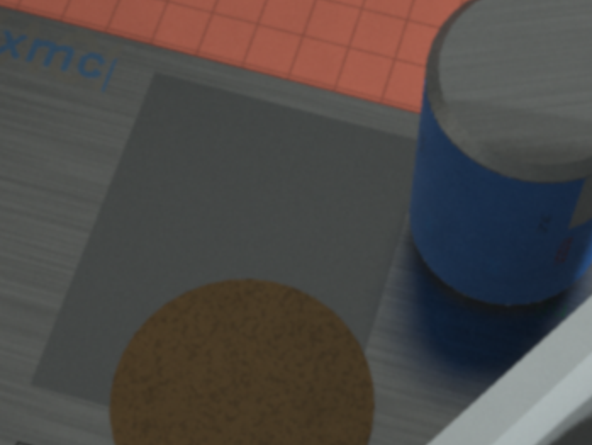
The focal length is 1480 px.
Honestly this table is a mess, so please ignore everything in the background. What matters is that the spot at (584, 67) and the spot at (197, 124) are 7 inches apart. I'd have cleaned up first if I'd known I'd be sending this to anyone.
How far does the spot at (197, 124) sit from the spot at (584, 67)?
7 inches

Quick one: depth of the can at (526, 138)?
18.1 inches

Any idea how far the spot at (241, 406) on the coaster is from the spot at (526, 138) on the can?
5.9 inches

